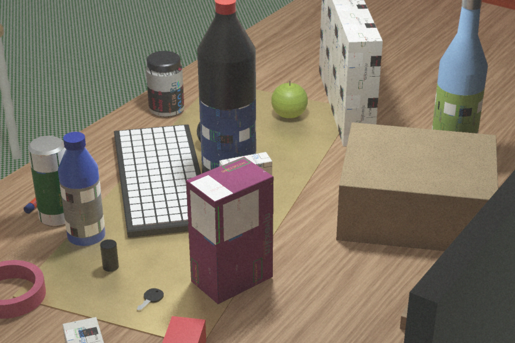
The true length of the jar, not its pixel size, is 12 centimeters.
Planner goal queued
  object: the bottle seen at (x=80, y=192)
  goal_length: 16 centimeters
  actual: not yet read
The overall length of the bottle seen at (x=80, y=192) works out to 18 centimeters.
